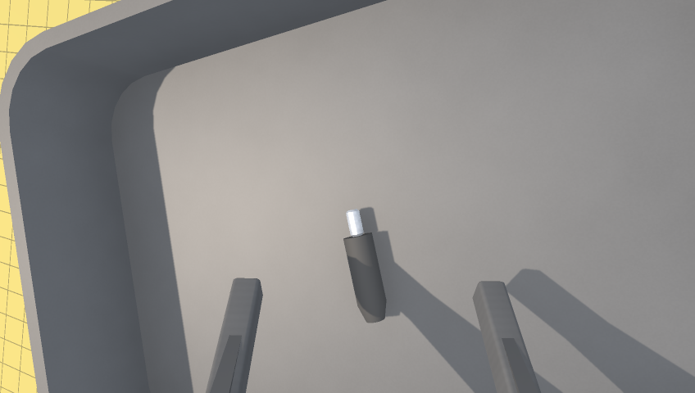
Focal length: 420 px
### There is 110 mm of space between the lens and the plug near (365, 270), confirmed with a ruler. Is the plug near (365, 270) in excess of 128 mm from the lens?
no

